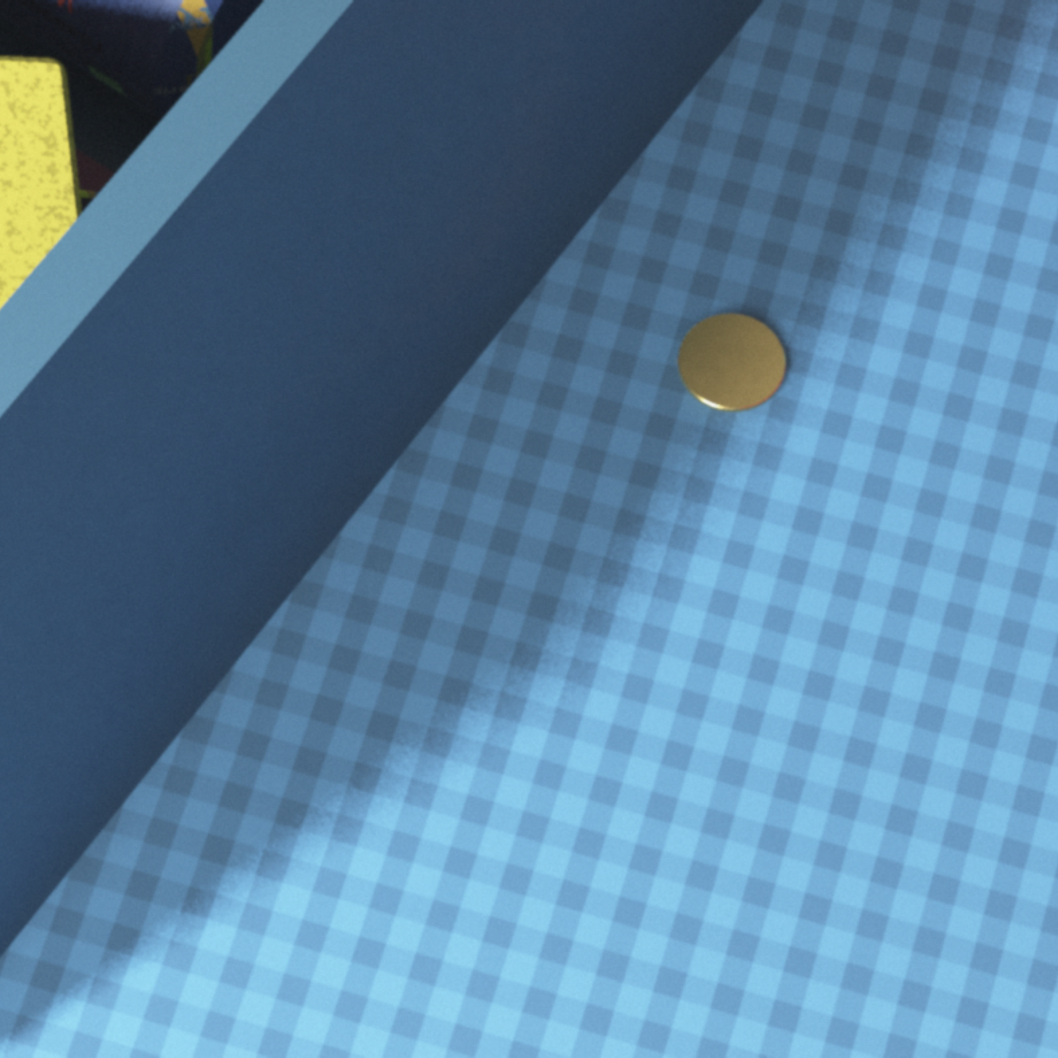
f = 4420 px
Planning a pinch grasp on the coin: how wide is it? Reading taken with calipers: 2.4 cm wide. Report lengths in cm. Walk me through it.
Physical size ≈ 2.4 cm (as stated)
There's nothing to calculate: the width is 2.4 cm.
